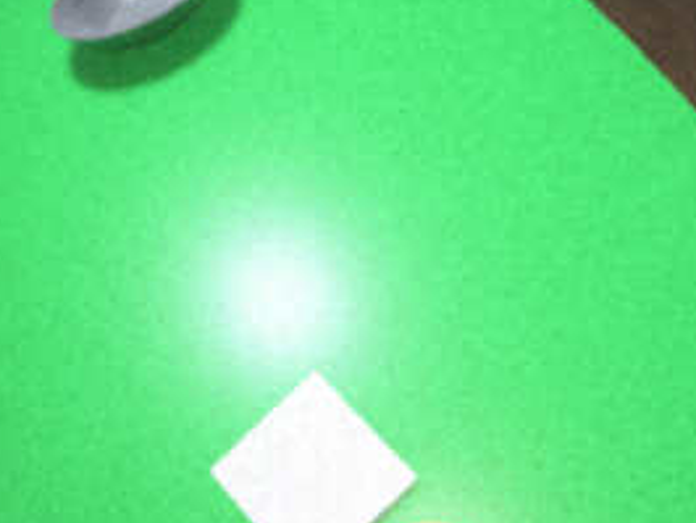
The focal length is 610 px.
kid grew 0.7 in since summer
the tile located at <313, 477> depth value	9.1 in
